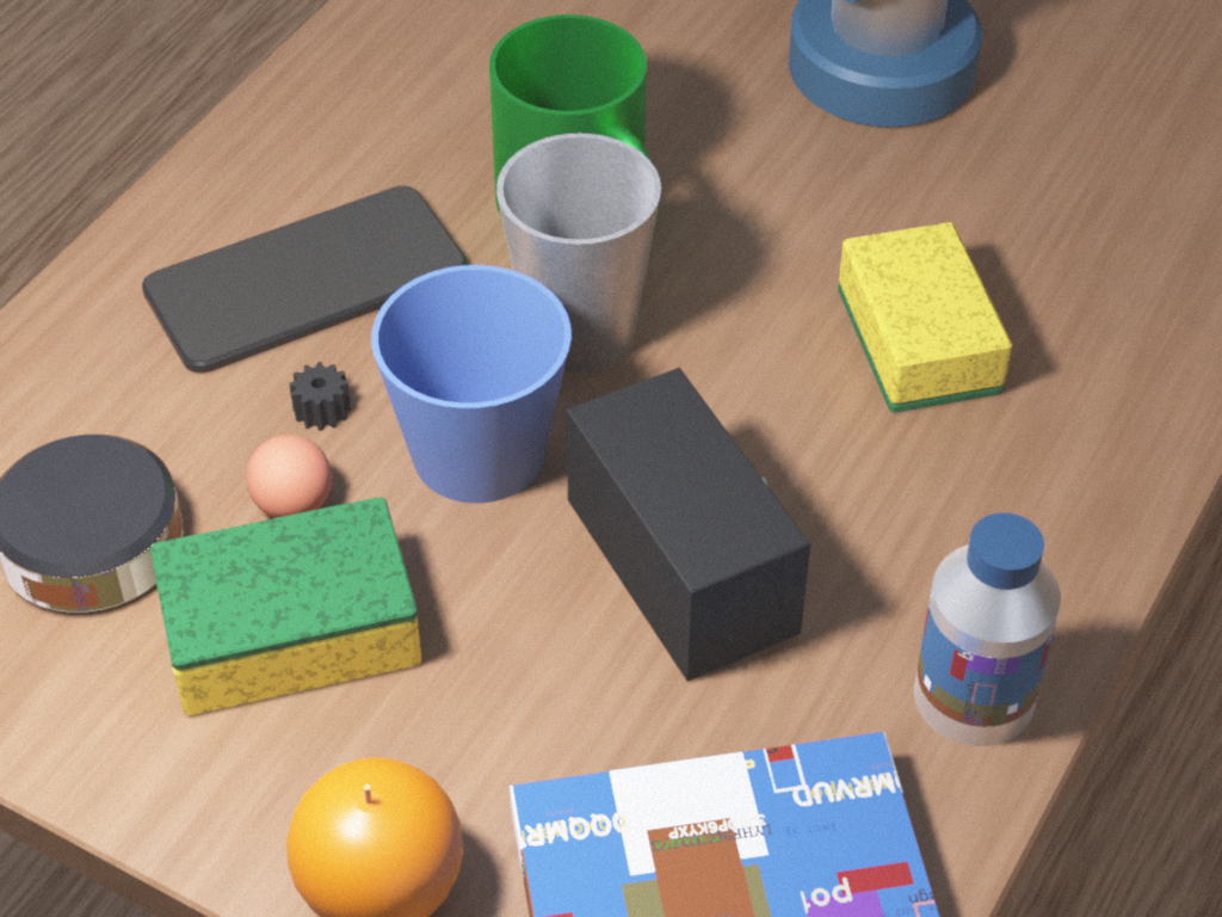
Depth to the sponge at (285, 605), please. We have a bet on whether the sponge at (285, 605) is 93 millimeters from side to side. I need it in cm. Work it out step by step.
Actual size ~ 10.6 cm
Opposite edges: (165, 630), (407, 580)
Size in pixels = sqrt((407 - 165)**2 + (630 - 580)**2) = 247 px
Focal length ~ 2280 px
Depth = focal length * actual size / size in pixels = 2280 * 10.6 / 247 = 97.8 cm
